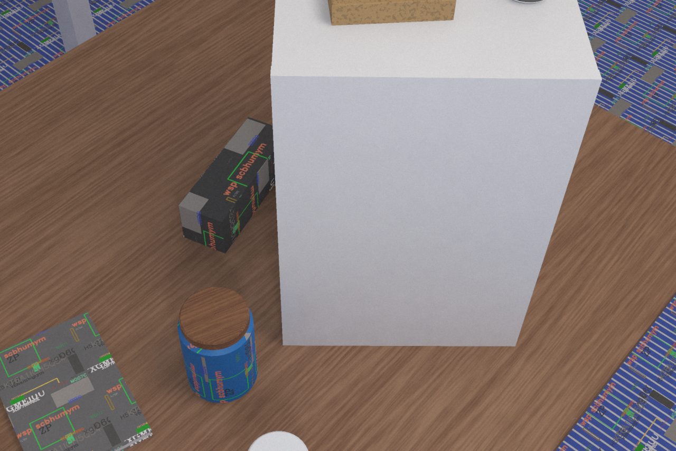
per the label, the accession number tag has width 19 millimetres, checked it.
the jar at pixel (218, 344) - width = 85 millimetres
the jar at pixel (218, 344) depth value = 999 millimetres
